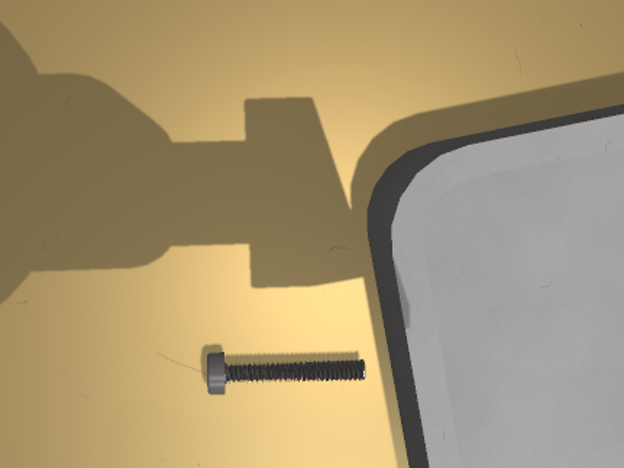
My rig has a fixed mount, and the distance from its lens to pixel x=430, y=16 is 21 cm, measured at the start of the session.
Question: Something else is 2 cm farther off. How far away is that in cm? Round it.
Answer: That comes to 23 cm.

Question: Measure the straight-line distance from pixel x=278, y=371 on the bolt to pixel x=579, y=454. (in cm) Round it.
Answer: 9 cm

